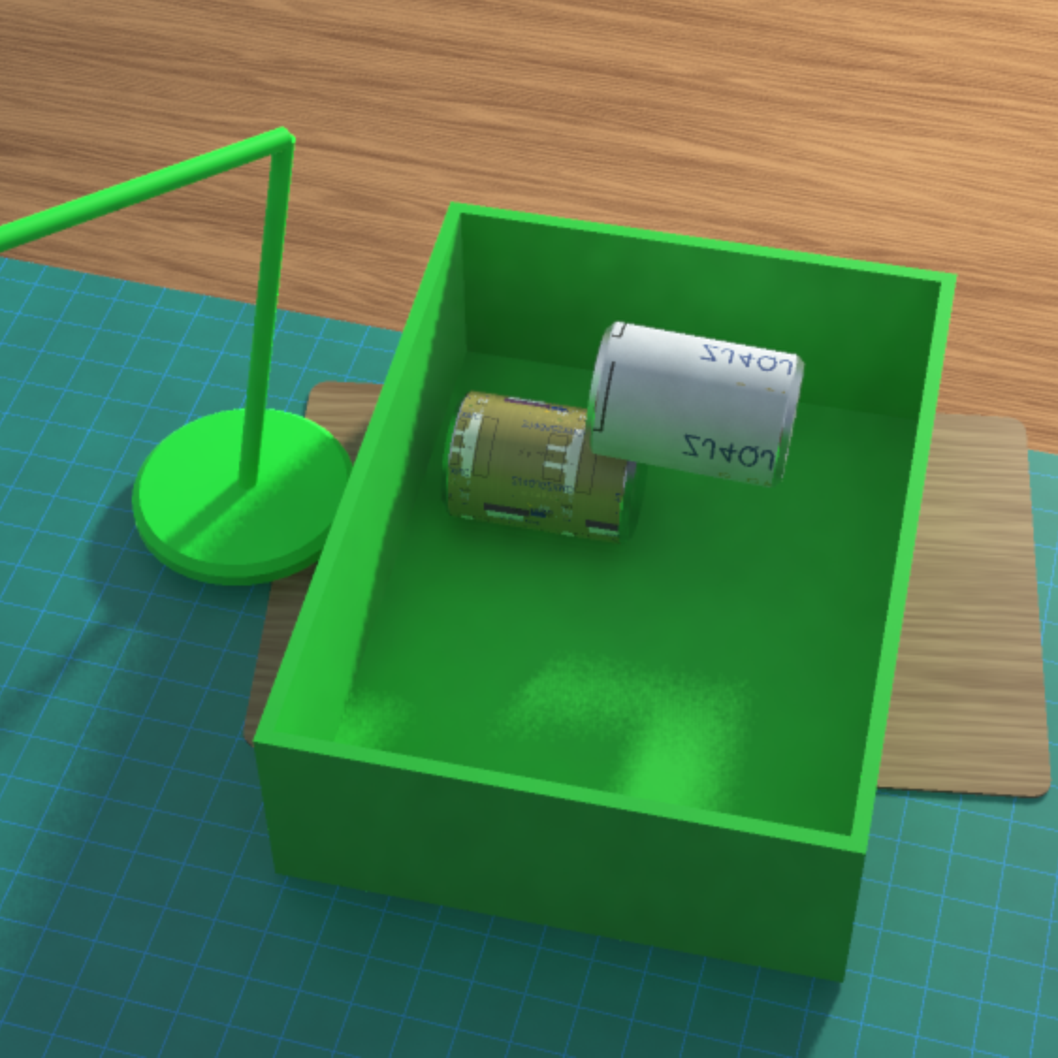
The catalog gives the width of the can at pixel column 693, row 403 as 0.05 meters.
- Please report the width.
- 0.05 meters
